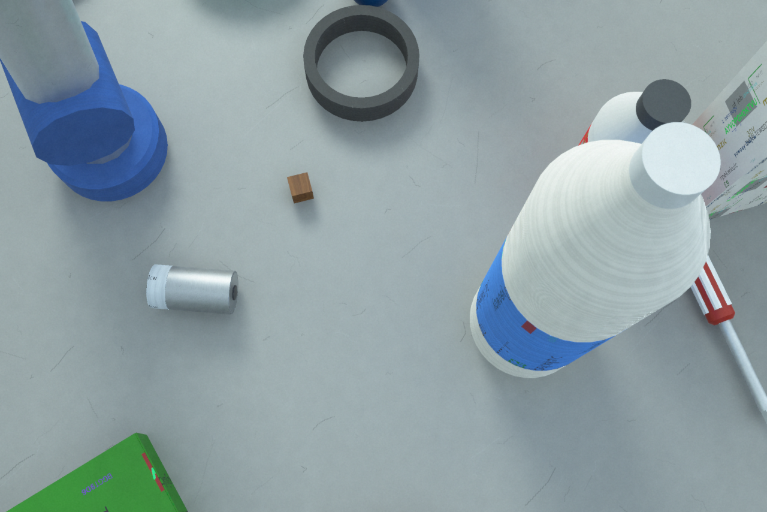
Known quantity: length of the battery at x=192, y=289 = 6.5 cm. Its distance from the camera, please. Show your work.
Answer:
Real size = 6.5 cm (given)
Edges: (147, 285), (237, 292)
Size in the image = √((237 − 147)² + (292 − 285)²) = 90 px
Focal length ≈ 770 px
Depth = focal length × real size ÷ size in the image = 770 × 6.5 ÷ 90 = 55.6 cm
